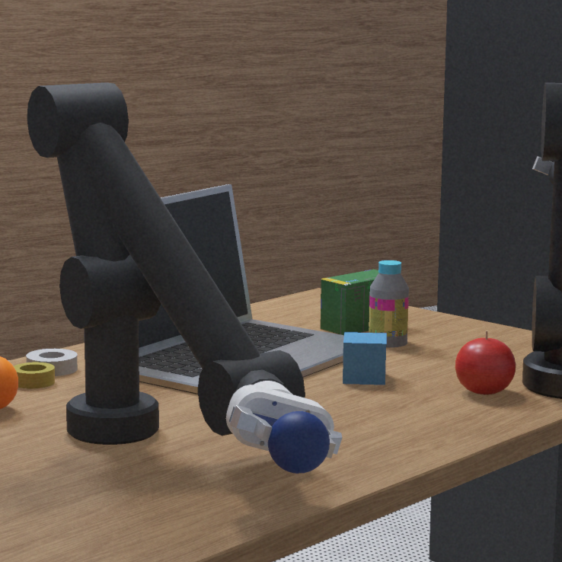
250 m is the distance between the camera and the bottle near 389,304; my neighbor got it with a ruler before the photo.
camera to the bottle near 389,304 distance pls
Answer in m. It looks closer to 2.11 m, so I'd double-check that 250 m.
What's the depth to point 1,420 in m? 1.79 m
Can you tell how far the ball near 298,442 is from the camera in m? 1.43 m
